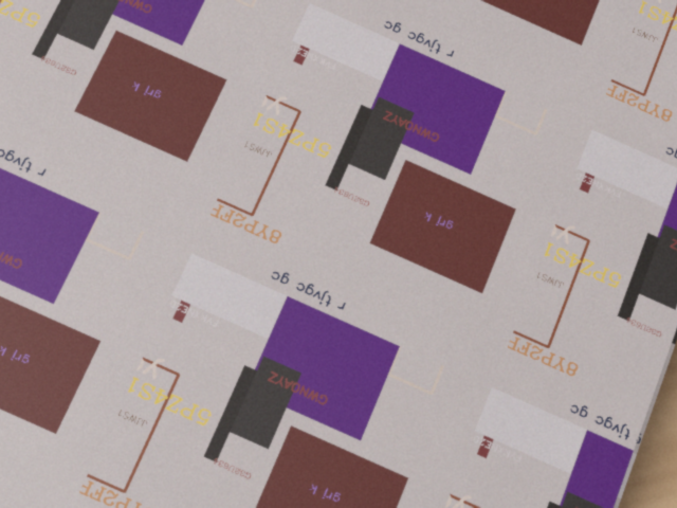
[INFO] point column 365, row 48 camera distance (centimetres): 53.3
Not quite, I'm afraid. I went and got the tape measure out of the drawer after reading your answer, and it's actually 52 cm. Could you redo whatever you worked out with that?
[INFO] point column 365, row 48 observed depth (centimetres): 52
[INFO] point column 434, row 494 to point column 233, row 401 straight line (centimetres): 4.2
